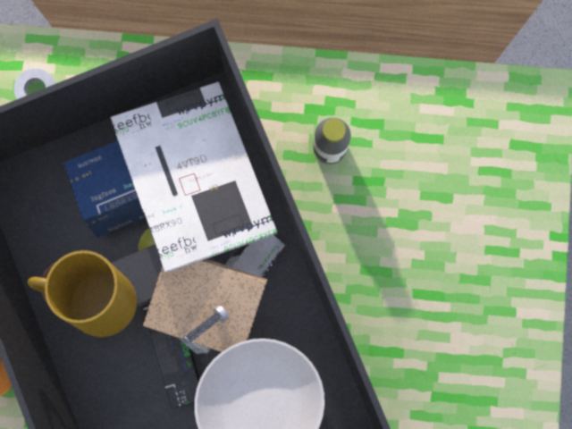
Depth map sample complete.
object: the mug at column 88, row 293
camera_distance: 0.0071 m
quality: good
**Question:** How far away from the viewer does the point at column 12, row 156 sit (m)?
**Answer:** 1.46 m

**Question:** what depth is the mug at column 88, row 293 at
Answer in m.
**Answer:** Roughly 1.3 m. The 0.0071 m figure must have the wrong number or unit.

